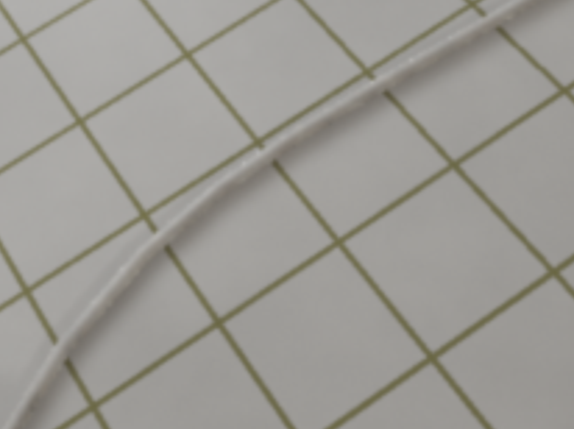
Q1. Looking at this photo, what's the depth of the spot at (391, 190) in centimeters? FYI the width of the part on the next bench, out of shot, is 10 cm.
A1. 20.1 centimeters.

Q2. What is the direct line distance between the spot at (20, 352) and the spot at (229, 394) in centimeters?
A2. 5.3 centimeters.

